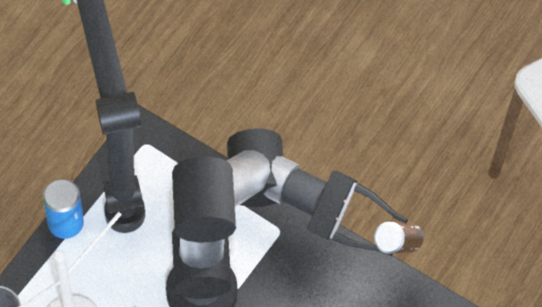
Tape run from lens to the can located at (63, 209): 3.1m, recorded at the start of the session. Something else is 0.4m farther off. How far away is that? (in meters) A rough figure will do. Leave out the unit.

3.5

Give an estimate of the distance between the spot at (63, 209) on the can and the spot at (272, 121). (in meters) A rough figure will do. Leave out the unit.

1.3

